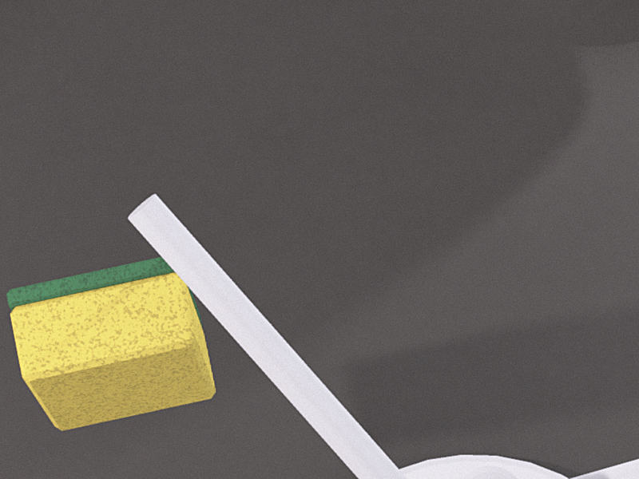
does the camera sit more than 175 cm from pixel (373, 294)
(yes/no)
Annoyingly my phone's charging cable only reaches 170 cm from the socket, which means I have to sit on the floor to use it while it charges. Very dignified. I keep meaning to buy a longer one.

No.

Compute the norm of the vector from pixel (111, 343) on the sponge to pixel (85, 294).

2 cm.

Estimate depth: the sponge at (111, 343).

98.3 cm.

